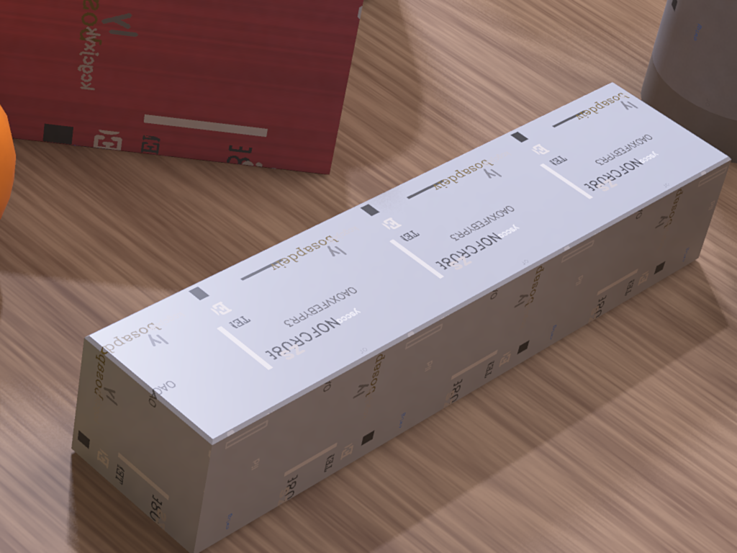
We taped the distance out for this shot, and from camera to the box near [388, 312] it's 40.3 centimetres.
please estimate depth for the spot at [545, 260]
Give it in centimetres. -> It's 42.4 centimetres away.
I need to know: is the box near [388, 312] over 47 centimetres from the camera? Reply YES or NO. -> NO.
